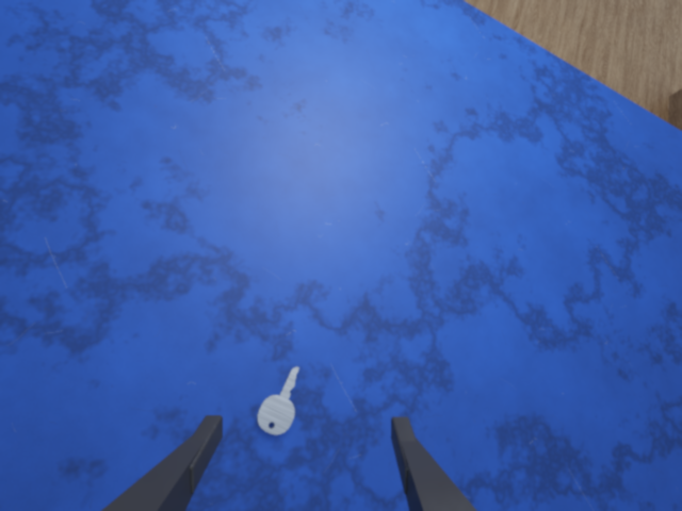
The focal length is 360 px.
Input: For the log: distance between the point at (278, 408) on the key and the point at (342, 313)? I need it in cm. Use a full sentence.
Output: In the real scene, the point at (278, 408) on the key and the point at (342, 313) are separated by 7.8cm, point to point.
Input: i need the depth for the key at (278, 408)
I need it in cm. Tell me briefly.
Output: The key at (278, 408) sits 23.4cm from the camera.
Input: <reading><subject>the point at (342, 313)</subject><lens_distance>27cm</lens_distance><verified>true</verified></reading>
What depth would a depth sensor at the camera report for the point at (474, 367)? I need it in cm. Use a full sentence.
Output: The distance between the lens and the point at (474, 367) is 28.5cm.
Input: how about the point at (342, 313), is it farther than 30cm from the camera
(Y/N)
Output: N
